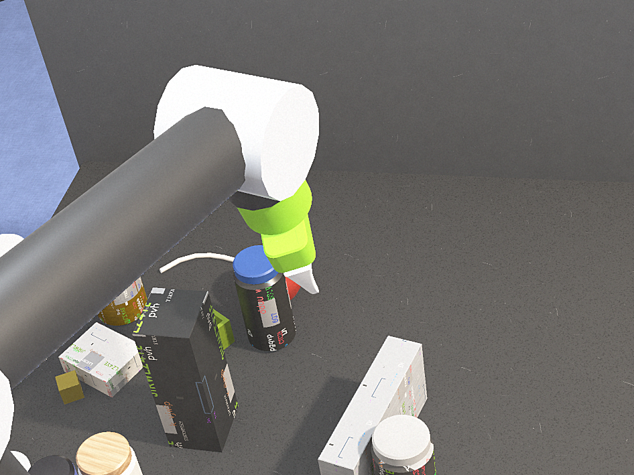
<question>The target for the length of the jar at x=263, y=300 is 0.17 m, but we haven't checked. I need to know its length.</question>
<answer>That's around 0.14 m.</answer>
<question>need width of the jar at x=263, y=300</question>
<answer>The jar at x=263, y=300: about 0.06 m.</answer>
